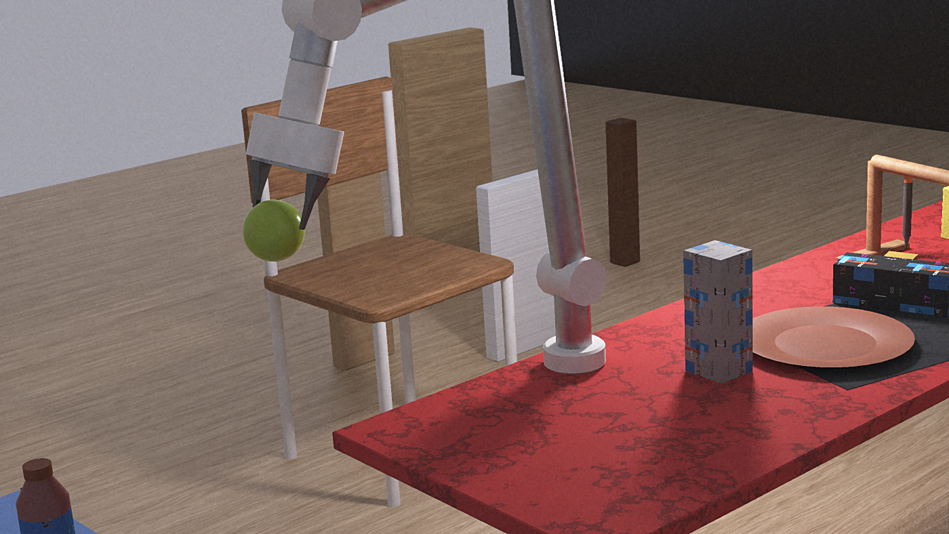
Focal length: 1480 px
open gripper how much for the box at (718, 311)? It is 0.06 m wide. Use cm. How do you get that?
Actual size = 6.0 cm (as stated)
No estimate is needed, so the answer is 6.0 cm.
